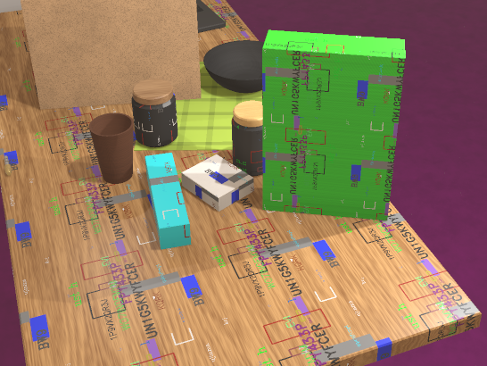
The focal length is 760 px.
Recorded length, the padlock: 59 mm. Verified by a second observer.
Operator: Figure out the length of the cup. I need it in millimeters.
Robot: 113
